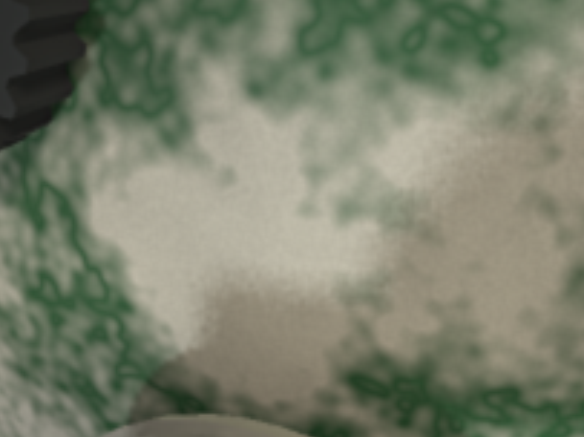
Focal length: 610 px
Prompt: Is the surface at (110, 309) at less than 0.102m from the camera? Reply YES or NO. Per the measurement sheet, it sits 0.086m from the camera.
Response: YES

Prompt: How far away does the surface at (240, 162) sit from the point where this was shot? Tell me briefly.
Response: That's 0.072m.

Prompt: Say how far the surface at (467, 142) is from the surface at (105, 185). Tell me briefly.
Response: It comes to 0.046m.

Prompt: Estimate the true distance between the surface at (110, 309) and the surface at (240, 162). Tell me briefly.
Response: 0.031m

